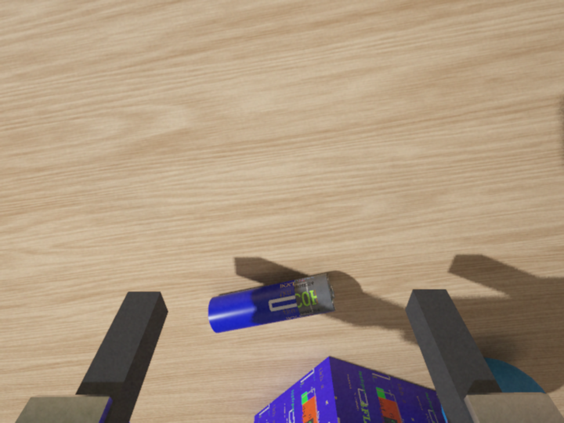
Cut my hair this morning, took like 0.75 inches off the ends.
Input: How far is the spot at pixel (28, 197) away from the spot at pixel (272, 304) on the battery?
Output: ~5.1 inches
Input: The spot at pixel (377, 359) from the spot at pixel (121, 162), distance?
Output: ~8.6 inches
